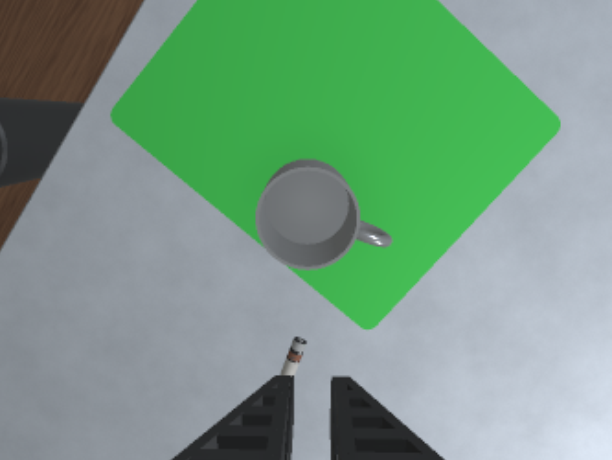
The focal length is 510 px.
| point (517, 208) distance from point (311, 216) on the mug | 20.1 cm |
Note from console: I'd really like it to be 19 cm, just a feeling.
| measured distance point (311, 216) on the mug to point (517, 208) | 20.1 cm |
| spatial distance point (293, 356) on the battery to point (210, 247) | 13.5 cm |
